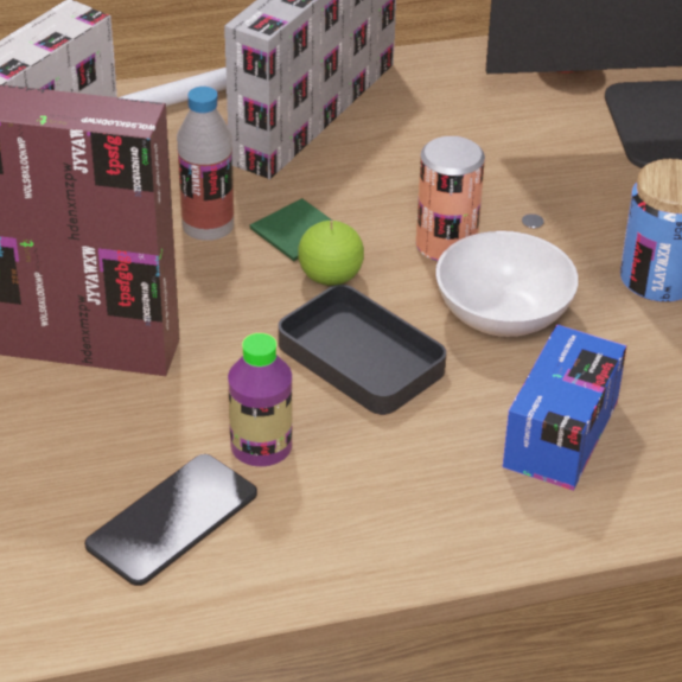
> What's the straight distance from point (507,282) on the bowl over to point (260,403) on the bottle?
0.37 meters
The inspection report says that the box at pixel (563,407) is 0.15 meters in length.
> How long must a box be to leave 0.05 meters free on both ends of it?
0.25 meters
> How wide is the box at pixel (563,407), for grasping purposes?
0.09 meters
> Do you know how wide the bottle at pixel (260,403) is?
0.06 meters
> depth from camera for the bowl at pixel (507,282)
1.83 meters
